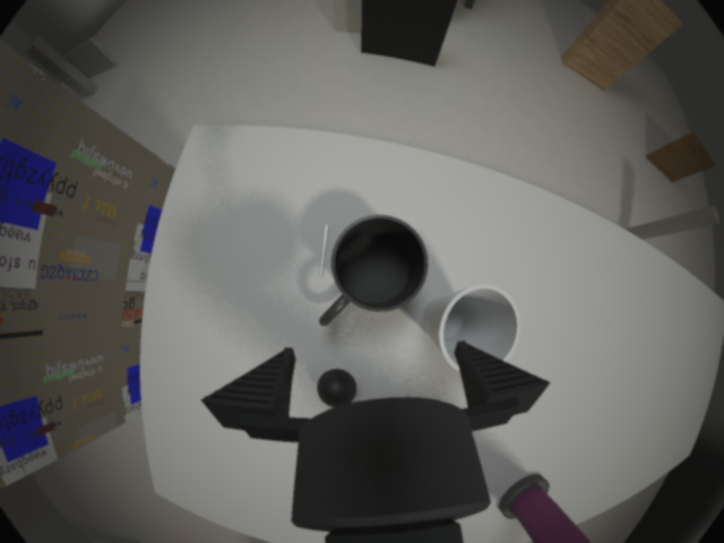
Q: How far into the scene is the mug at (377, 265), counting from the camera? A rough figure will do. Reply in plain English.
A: About 29 centimeters.
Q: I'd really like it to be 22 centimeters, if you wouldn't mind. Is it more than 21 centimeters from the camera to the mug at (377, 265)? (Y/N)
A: Y.
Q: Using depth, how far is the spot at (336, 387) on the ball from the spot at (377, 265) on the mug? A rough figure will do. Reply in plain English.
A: Estimated: 13 centimeters.
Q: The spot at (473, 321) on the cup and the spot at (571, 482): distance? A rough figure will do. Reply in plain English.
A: Roughly 43 centimeters.
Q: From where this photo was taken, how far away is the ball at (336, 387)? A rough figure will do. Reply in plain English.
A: About 24 centimeters.
